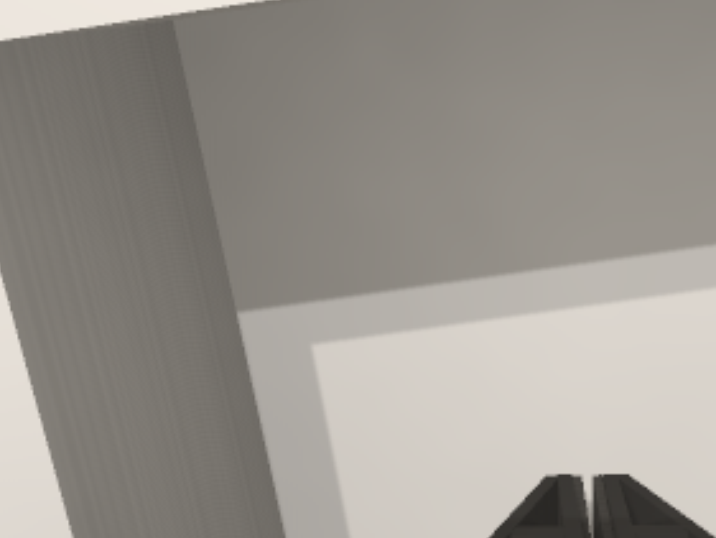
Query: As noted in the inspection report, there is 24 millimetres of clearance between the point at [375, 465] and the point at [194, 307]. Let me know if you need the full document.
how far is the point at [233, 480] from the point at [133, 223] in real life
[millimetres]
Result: 24 millimeters
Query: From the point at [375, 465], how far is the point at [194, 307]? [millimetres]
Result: 24 millimeters
